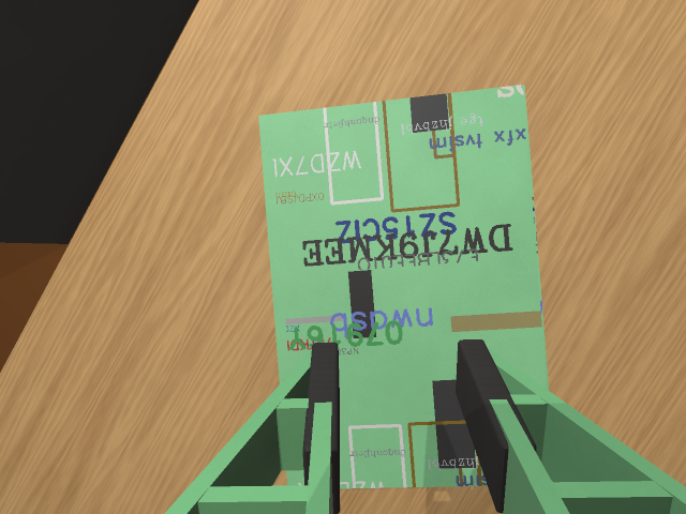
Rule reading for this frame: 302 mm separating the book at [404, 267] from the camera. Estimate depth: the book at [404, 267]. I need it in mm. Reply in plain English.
It's 302 mm.

